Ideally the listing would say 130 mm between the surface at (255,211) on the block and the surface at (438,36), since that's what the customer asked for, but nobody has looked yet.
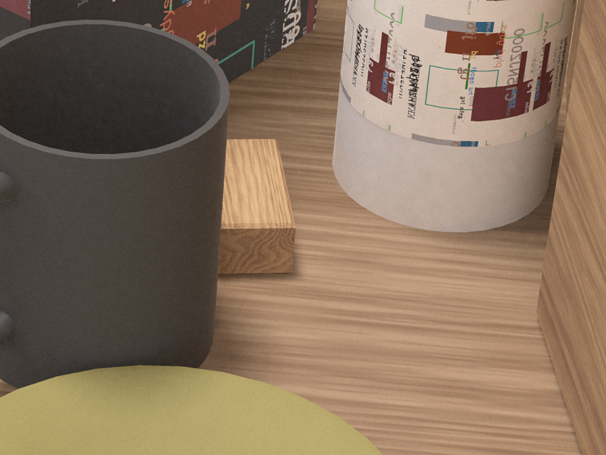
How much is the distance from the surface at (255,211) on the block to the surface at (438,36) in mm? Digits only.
95
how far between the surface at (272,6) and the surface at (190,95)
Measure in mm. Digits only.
180
